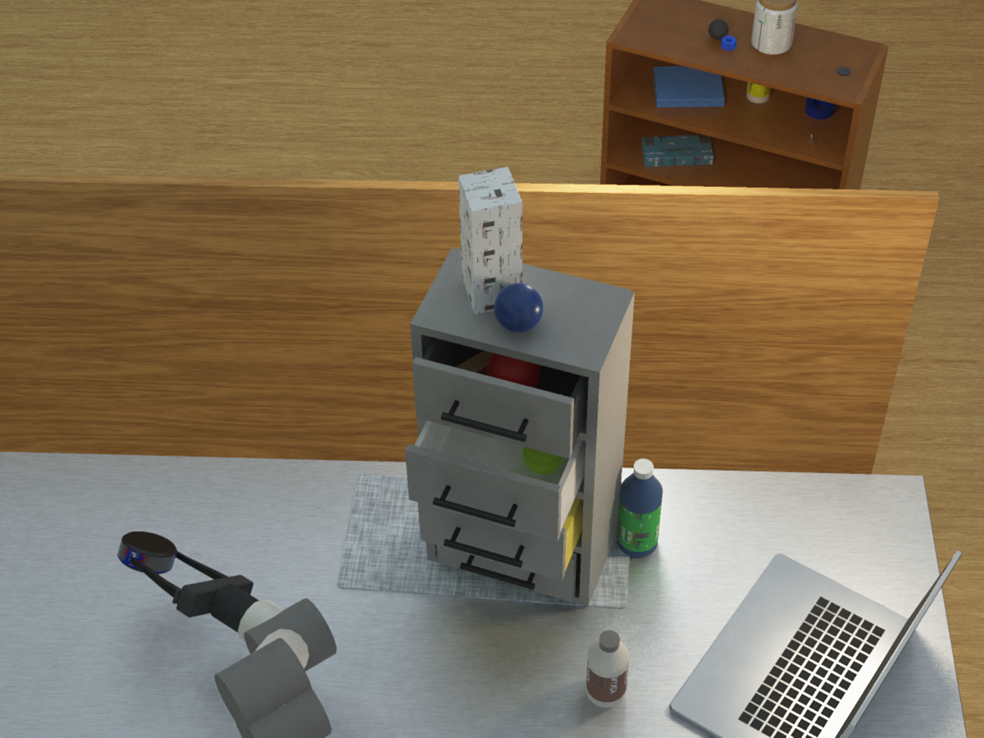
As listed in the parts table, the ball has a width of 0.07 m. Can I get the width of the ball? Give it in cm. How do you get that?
Real span ≈ 7.0 cm (from the question)
There's nothing to calculate: the width is 7.0 cm.
